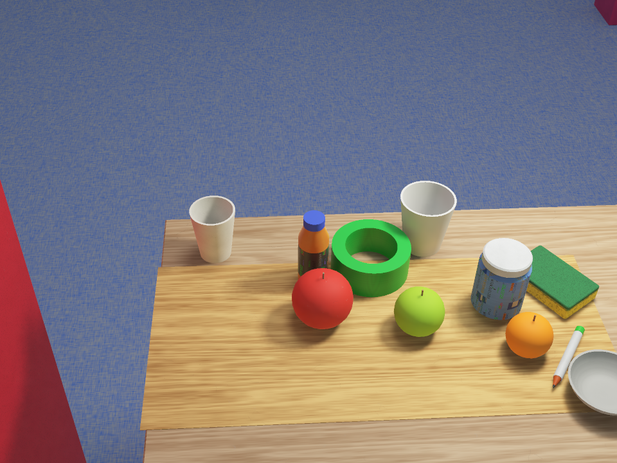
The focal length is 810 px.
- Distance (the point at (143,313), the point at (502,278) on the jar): 50.3 in
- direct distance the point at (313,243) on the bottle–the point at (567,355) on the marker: 14.6 in
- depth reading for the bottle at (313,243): 43.7 in
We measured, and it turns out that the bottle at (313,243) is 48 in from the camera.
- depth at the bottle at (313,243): 48 in
